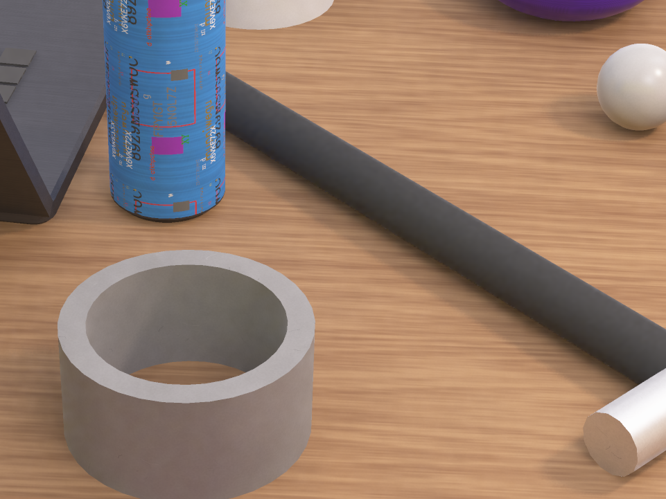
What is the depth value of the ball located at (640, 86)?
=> 88.6 cm
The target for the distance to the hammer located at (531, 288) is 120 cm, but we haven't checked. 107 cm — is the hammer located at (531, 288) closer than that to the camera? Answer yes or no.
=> yes
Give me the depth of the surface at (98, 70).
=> 92.1 cm
